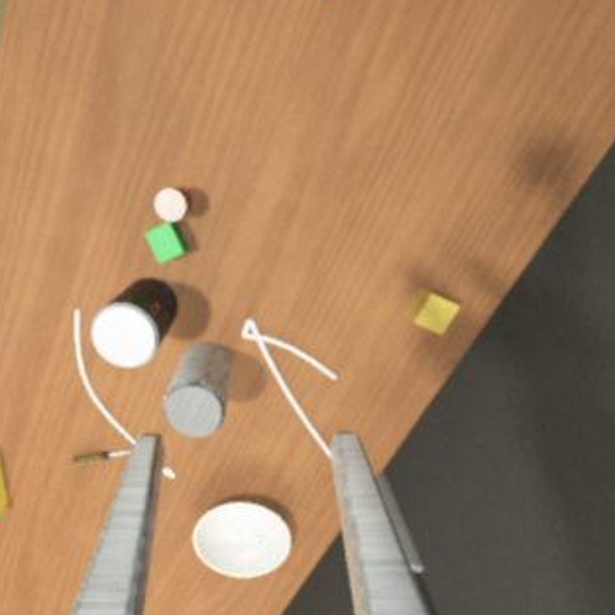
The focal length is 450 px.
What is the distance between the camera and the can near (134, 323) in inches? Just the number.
15.9

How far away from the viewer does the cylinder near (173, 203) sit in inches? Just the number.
17.6

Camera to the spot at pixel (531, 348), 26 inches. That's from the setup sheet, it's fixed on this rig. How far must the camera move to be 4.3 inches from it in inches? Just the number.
21.7

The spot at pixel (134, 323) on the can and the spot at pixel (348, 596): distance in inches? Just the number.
25.7

